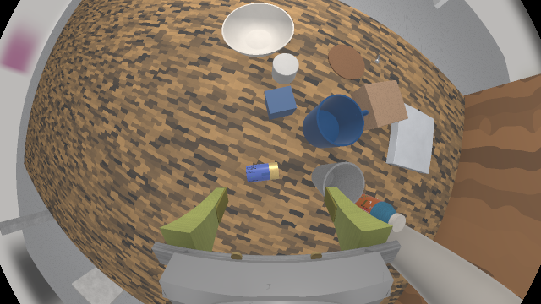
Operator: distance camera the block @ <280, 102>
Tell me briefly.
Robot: Measured from the camera, the block @ <280, 102> is 31.3 centimeters away.
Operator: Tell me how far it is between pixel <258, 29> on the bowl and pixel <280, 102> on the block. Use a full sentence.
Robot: In the real scene, pixel <258, 29> on the bowl and pixel <280, 102> on the block are separated by 21.6 centimeters, point to point.
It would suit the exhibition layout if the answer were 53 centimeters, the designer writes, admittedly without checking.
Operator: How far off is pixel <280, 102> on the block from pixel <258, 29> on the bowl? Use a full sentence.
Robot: As the crow flies, pixel <258, 29> on the bowl to pixel <280, 102> on the block is 21.6 centimeters.
